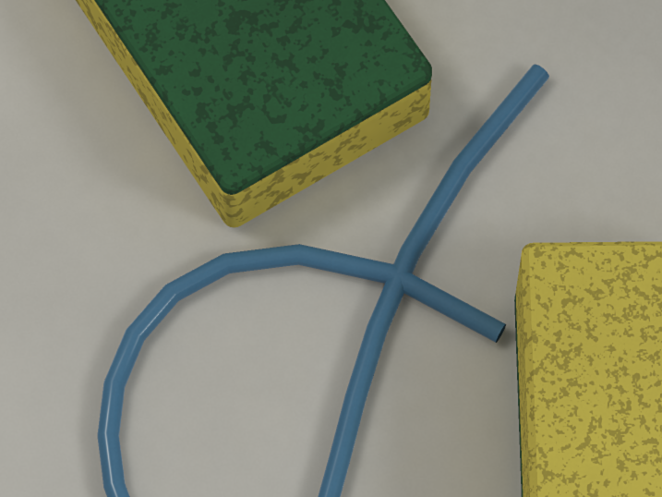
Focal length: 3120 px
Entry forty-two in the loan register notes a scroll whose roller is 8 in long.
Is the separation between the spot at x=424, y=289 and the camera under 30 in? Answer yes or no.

no

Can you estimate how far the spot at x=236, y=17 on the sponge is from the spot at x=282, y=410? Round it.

5 in

